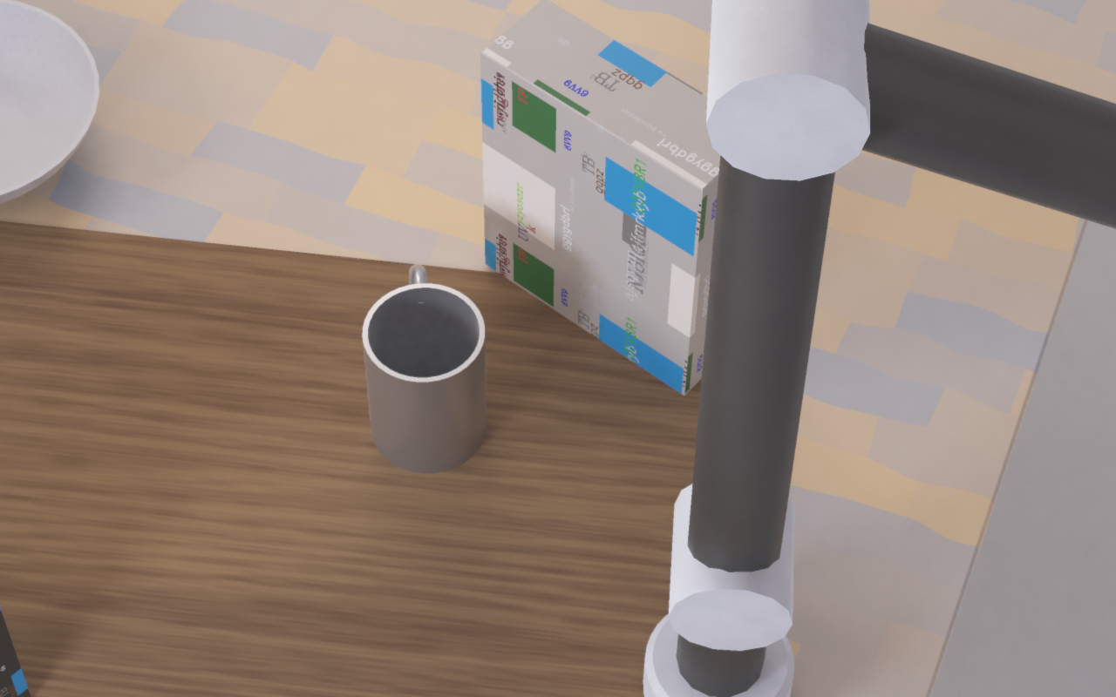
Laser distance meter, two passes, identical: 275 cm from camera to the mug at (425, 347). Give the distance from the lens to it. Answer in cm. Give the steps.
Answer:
Depth = 275.0 cm (given)
So the depth is 275.0 cm.
